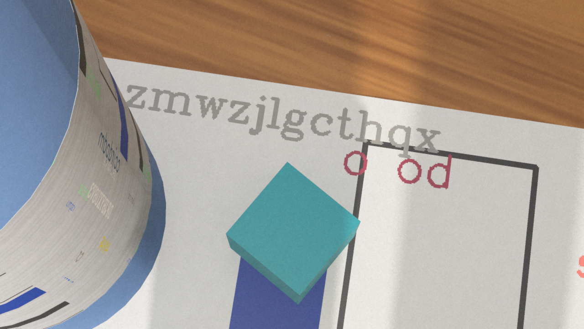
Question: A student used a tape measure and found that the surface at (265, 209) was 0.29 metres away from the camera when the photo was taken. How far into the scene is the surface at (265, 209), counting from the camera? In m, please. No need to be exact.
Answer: 0.29 metres.

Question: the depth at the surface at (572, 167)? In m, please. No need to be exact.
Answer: 0.32 metres.

